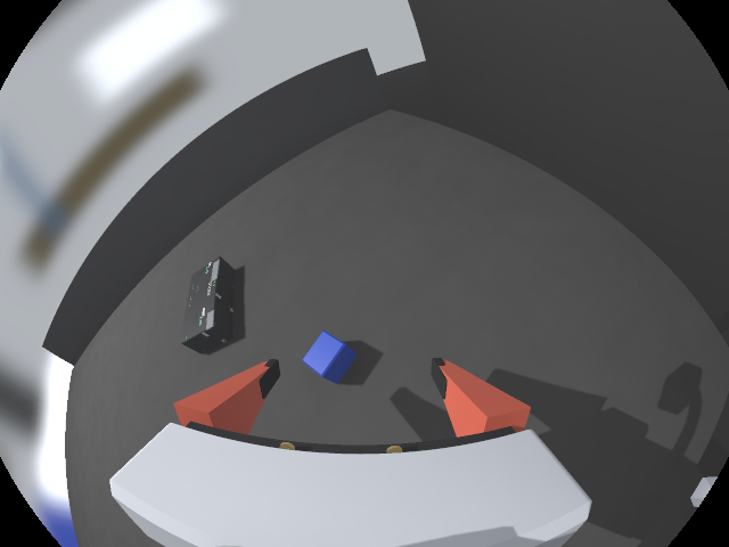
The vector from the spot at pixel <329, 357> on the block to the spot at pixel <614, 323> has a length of 10.1 inches.
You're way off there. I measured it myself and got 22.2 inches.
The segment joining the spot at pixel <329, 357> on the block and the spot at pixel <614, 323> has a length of 22.2 inches.
